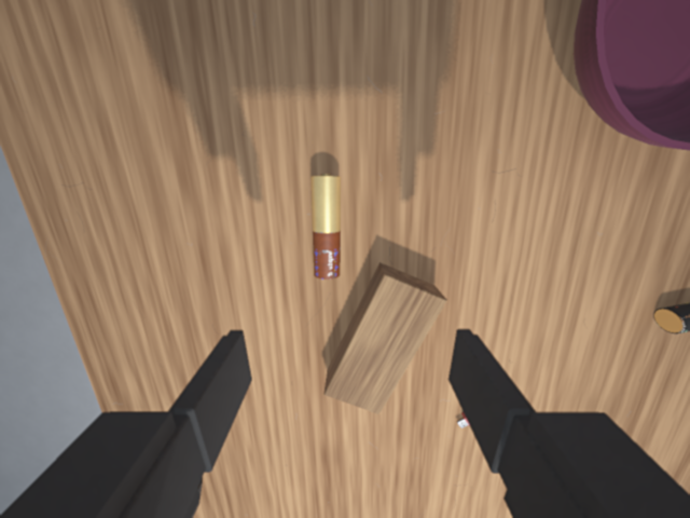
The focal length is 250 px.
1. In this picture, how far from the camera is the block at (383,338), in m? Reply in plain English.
The z-distance from the camera to the block at (383,338) is 0.168 m.
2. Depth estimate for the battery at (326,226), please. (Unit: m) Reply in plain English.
In camera coordinates, the battery at (326,226) has a depth of 0.156 m.
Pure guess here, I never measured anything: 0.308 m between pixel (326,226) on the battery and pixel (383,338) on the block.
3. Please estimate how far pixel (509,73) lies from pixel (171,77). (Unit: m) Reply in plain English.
The straight-line distance between pixel (509,73) and pixel (171,77) is 0.199 m.
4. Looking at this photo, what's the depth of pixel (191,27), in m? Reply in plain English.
The range from the camera to pixel (191,27) is 0.143 m.
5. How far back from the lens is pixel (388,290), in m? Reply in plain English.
The range from the camera to pixel (388,290) is 0.159 m.
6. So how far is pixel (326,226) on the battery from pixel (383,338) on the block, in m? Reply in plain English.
The Euclidean distance from pixel (326,226) on the battery to pixel (383,338) on the block measures 0.083 m.
